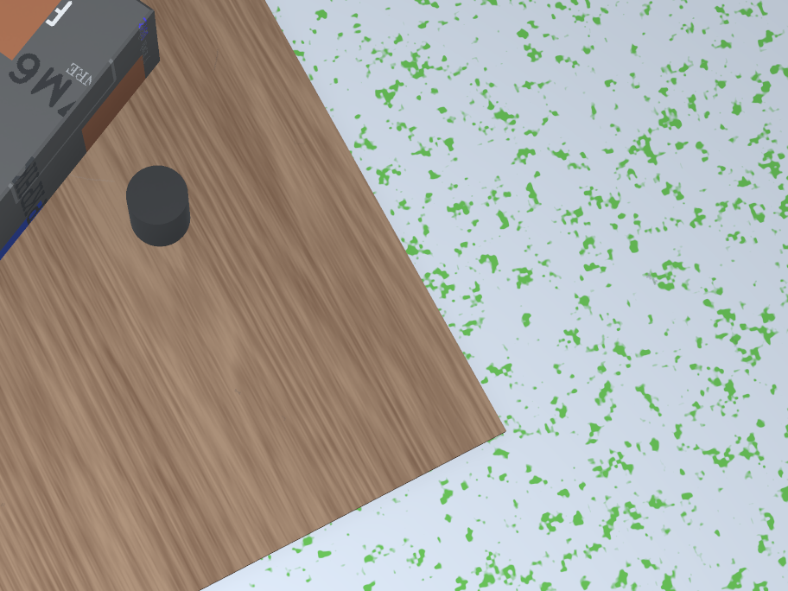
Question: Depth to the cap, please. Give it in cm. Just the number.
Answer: 59.2

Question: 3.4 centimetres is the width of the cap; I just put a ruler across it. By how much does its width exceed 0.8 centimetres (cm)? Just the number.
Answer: 2.6

